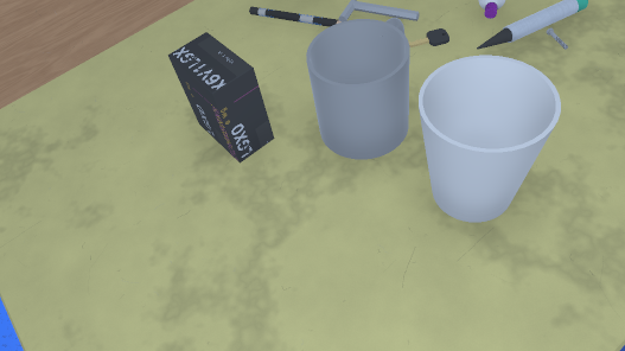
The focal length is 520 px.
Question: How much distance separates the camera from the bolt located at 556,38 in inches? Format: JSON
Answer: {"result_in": 19.9}

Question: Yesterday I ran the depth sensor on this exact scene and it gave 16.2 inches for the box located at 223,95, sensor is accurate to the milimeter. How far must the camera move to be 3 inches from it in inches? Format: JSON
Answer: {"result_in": 13.2}

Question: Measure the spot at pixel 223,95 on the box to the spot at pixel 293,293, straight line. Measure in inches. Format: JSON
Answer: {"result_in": 6.4}

